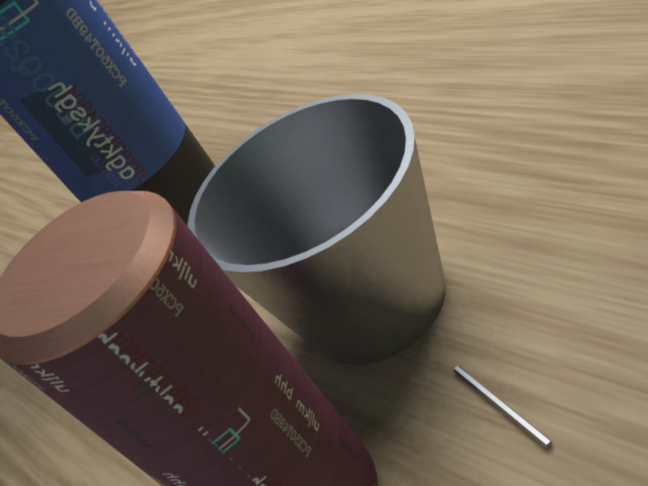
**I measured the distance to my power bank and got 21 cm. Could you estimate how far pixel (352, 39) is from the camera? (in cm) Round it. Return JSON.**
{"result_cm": 48}

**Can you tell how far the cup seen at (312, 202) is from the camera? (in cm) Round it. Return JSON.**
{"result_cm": 31}

